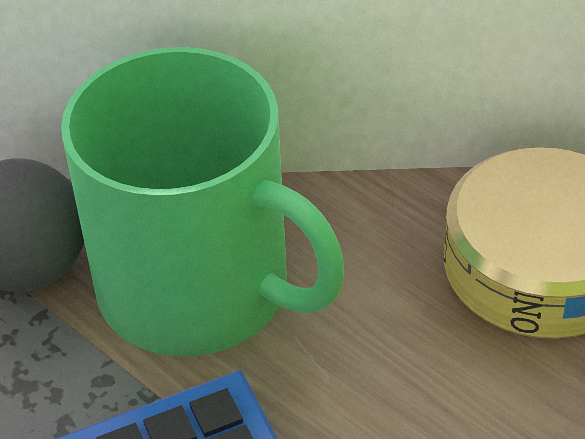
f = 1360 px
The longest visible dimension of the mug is 126 millimeters.
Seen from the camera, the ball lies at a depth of 555 millimeters.
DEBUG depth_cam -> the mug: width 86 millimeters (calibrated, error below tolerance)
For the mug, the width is 86 millimeters.
